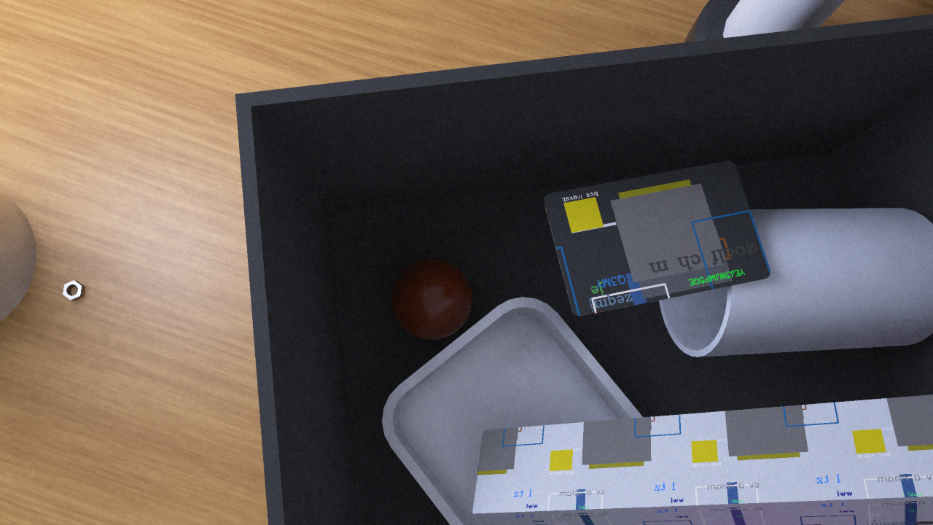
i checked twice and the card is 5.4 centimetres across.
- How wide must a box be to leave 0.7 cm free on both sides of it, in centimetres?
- 6.8 cm
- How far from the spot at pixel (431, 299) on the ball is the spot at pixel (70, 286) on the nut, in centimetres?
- 21 cm
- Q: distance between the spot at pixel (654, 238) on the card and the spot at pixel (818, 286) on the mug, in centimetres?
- 7.6 cm
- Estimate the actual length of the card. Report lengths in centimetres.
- 8.6 cm
